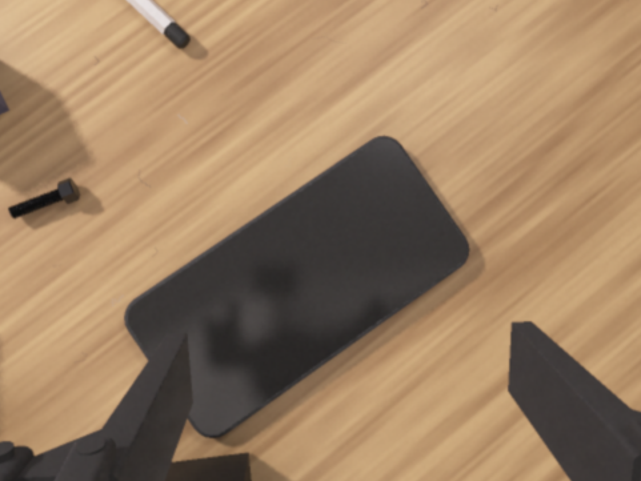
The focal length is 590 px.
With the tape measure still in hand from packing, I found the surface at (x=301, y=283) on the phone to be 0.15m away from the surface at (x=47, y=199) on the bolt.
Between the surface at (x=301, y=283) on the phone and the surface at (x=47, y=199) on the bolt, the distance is 0.15m.
